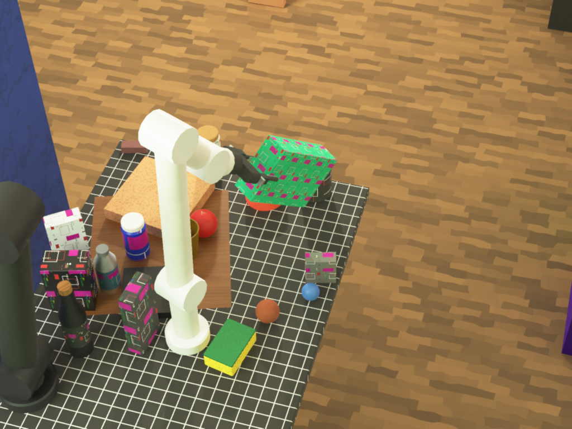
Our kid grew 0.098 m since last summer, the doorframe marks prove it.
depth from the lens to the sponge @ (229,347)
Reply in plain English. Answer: I'd say 2.43 m.
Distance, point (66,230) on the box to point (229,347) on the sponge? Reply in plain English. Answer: Around 0.48 m.
